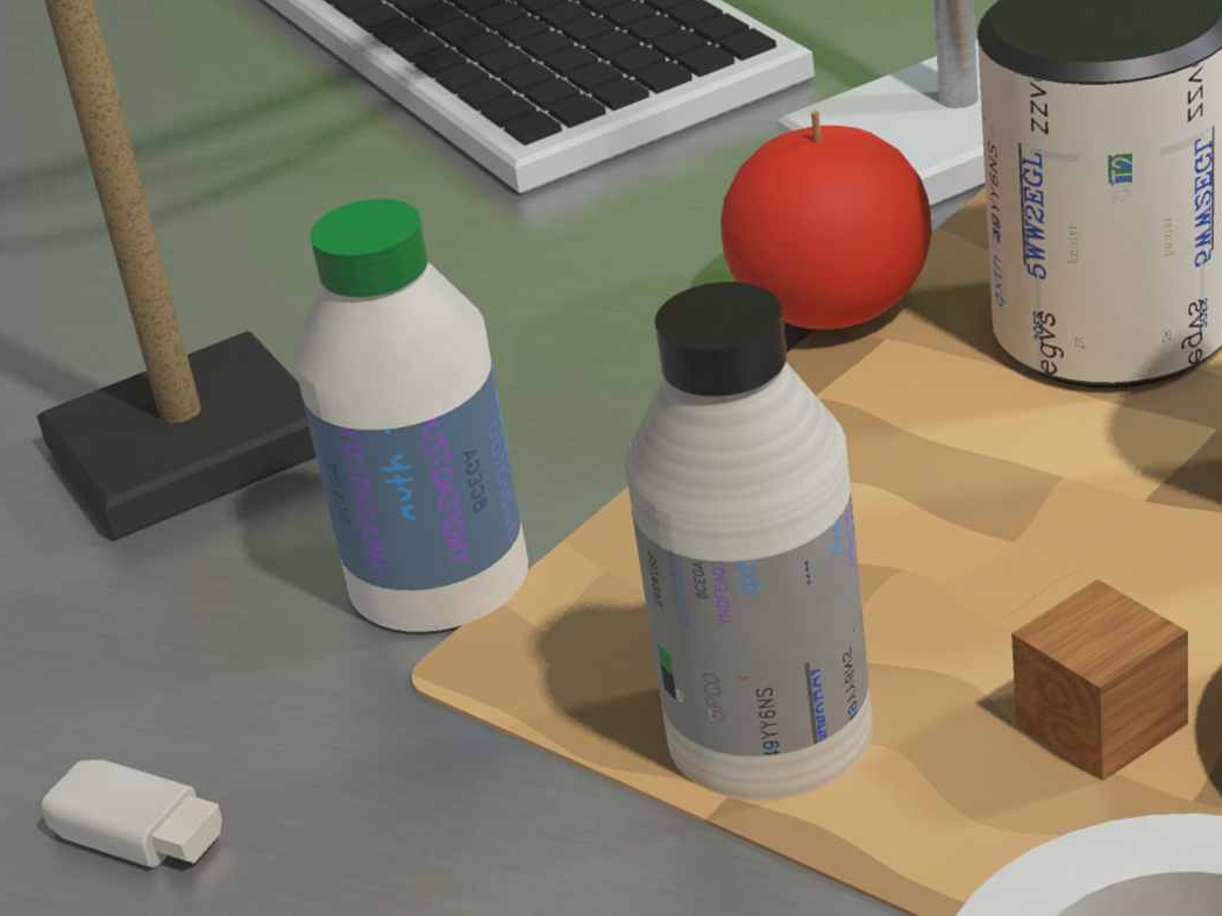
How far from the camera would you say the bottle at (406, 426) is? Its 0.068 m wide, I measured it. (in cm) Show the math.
Real size = 6.8 cm (your figure)
Endpoints: (310, 433), (498, 395)
Apparent size = √((498 − 310)² + (433 − 395)²) = 192 px
Focal length ≈ 2550 px
Depth = focal length × real size / apparent size = 2550 × 6.8 / 192 = 90.3 cm
